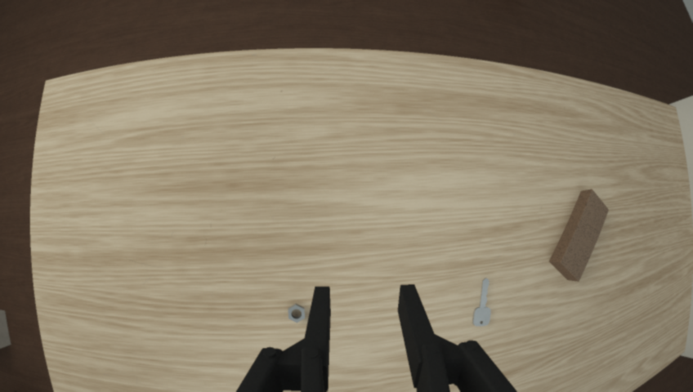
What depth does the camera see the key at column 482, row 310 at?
346 mm.

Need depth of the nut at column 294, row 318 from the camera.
313 mm.

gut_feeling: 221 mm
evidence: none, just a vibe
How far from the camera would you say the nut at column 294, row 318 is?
313 mm.

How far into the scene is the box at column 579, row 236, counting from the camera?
354 mm.

